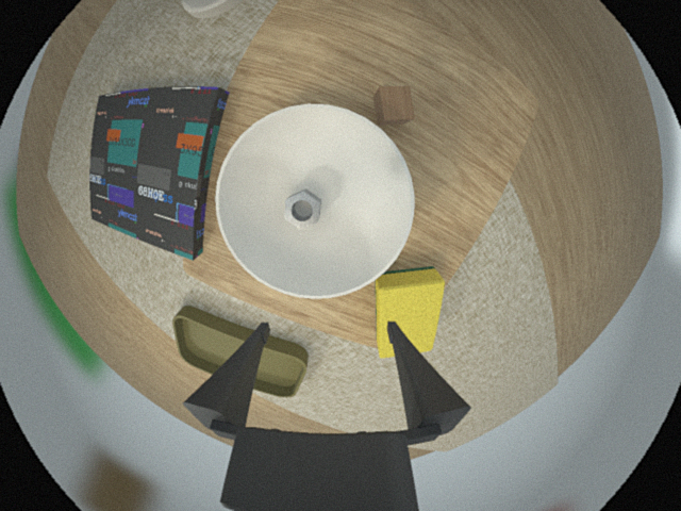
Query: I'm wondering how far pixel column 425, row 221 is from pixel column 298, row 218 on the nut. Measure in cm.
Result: Roughly 13.1cm in a straight line.
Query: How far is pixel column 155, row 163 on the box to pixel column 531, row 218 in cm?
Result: Roughly 166.2cm in a straight line.
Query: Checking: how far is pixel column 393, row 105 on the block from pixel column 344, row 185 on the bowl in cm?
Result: Just about 8.8cm.
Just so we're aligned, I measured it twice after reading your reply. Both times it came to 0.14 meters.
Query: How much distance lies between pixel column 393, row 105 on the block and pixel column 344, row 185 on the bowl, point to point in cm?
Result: I get 14cm.
